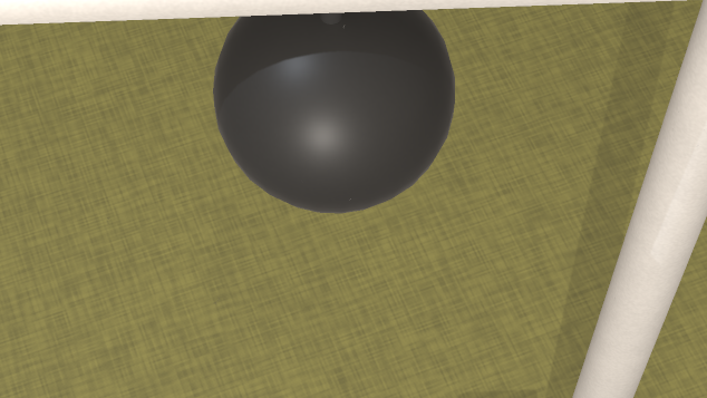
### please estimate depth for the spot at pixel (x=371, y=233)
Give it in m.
0.679 m

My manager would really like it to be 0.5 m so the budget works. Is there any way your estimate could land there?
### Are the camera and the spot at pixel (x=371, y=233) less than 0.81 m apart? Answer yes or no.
yes

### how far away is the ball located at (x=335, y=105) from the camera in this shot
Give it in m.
0.269 m

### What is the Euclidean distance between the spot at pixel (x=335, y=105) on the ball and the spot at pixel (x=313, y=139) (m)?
0.007 m

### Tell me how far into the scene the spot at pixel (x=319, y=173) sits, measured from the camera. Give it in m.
0.275 m

